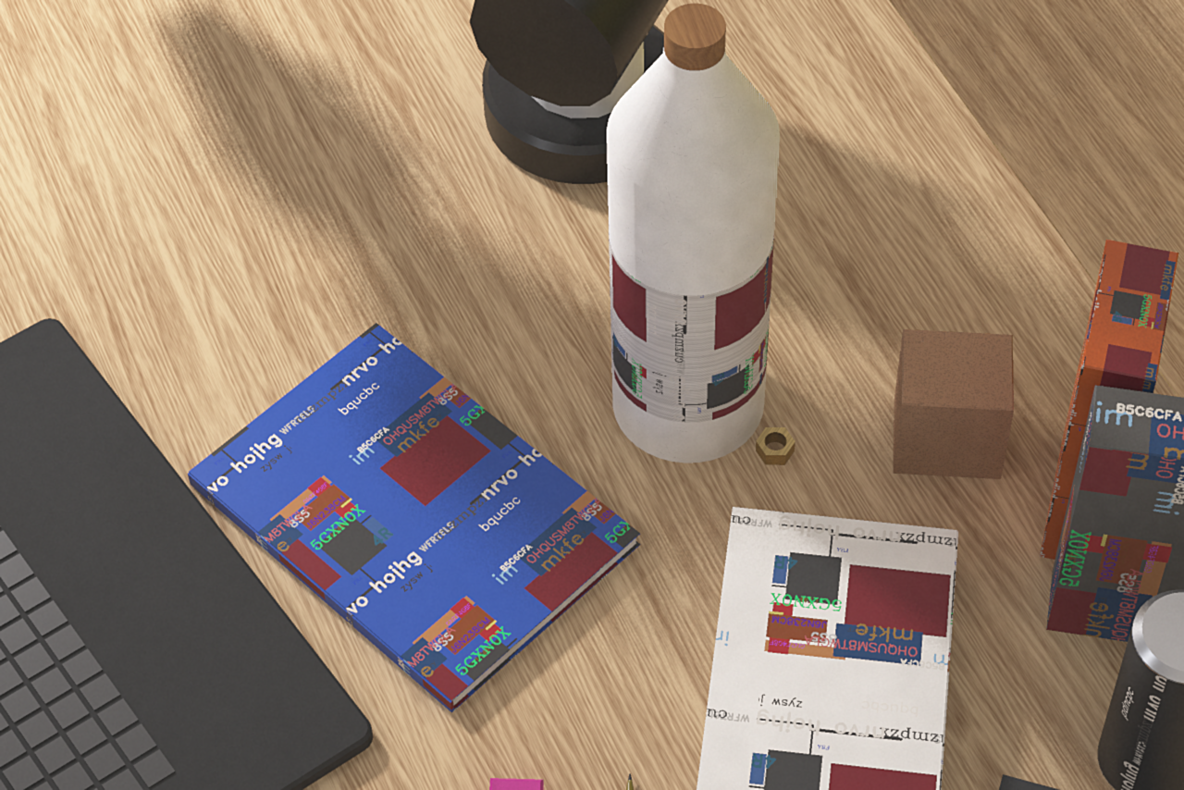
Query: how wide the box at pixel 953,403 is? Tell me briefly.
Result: For the box at pixel 953,403, the width is 0.2 feet.
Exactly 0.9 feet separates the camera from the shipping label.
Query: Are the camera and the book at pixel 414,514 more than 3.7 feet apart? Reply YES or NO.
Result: YES
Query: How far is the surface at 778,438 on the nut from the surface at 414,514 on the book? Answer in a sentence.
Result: A string stretched from the surface at 778,438 on the nut to the surface at 414,514 on the book would measure 0.7 feet.
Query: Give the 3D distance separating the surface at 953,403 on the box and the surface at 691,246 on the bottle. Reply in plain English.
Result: Straight-line distance, the surface at 953,403 on the box to the surface at 691,246 on the bottle: 0.6 feet.
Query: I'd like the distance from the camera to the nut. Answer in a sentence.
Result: The range from the camera to the nut is 4.9 feet.
